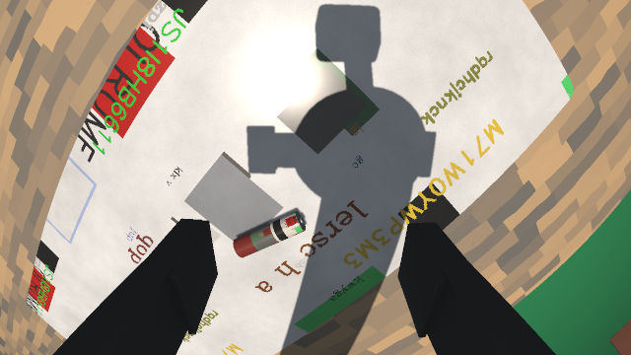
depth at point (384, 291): 0.236 metres.
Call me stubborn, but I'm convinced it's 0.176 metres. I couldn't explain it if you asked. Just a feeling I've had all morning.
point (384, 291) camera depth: 0.236 metres.
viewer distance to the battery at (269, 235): 0.2 metres.
